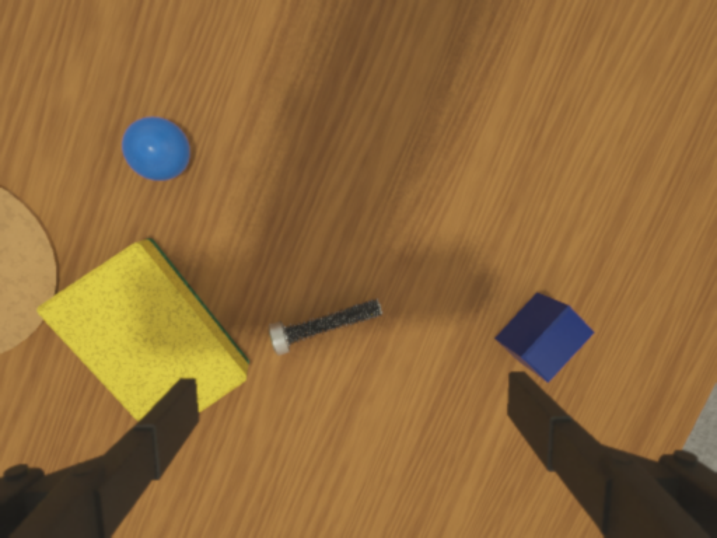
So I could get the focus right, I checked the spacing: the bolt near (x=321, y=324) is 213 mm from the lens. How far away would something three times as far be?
639 mm
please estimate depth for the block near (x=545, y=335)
214 mm
